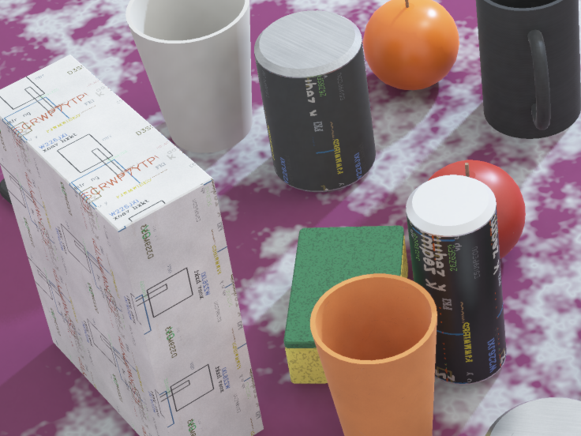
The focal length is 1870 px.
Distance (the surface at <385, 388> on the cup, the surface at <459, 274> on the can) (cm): 9
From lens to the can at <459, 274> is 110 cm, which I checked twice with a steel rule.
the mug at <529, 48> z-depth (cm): 128
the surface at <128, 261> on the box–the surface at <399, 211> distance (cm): 32
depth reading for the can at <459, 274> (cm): 110
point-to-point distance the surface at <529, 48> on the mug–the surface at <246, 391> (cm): 33
